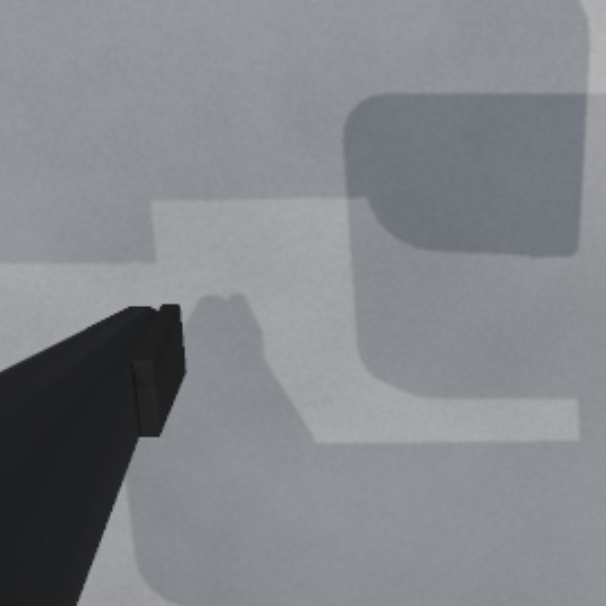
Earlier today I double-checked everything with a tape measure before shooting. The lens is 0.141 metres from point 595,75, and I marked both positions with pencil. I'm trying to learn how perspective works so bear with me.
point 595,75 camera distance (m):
0.141
